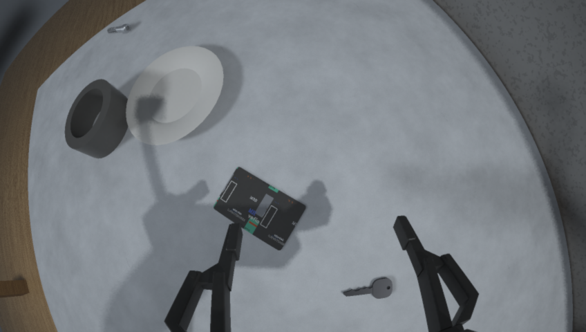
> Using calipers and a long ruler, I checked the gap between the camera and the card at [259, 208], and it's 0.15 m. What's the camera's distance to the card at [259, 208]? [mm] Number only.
150
